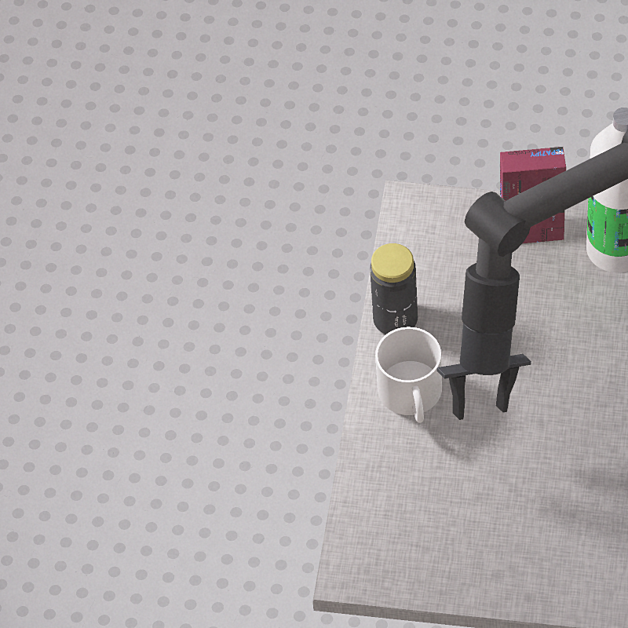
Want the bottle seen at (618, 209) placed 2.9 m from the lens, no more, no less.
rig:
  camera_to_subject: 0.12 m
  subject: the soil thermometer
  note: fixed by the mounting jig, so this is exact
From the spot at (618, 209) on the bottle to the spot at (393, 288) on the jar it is 0.3 m.
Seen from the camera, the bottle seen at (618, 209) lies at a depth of 4.2 m.
